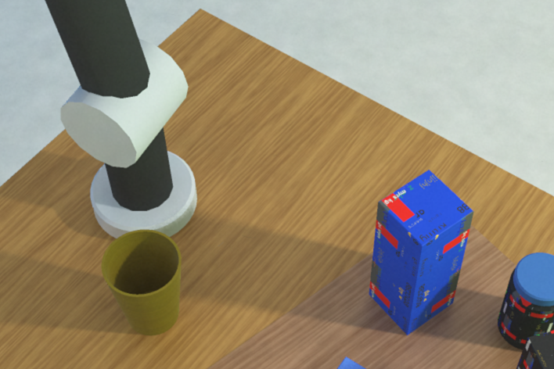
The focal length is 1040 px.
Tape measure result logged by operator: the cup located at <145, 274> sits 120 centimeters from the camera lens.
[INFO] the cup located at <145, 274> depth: 120 centimeters
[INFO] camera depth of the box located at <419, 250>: 104.7 centimeters
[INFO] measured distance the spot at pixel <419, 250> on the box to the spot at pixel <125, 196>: 37.8 centimeters
